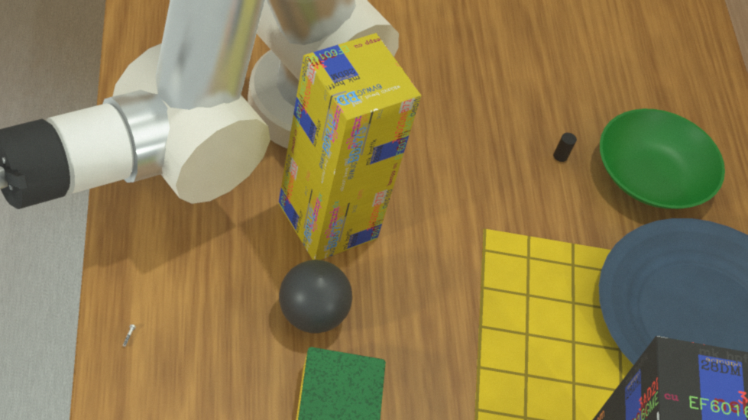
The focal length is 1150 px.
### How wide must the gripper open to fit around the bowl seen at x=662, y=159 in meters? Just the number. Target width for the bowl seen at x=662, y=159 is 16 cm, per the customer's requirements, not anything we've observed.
0.129

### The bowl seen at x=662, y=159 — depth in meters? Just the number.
1.208

